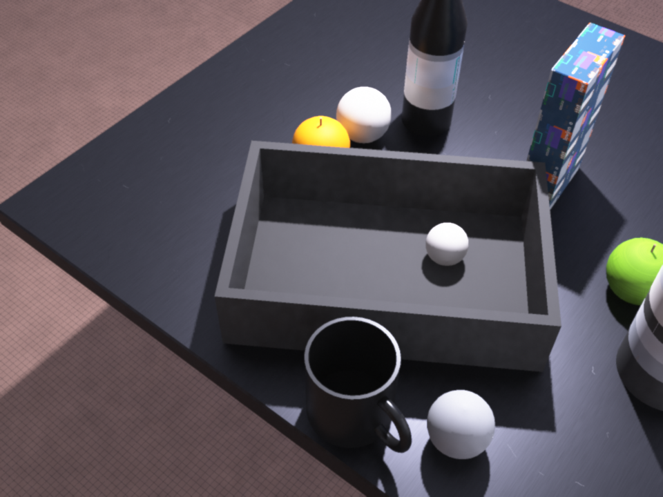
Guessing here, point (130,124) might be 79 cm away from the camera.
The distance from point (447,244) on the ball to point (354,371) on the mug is 15.7 cm.
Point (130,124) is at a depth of 95.4 cm.
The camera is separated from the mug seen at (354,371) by 73.7 cm.
